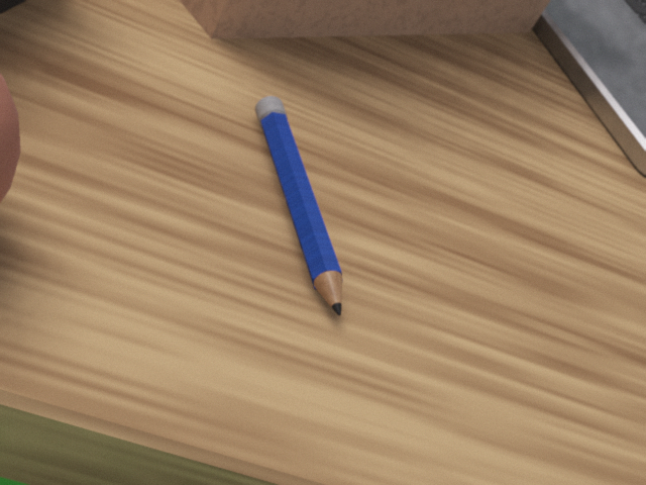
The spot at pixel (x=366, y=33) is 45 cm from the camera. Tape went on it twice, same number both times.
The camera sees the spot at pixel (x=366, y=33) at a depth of 45 cm.
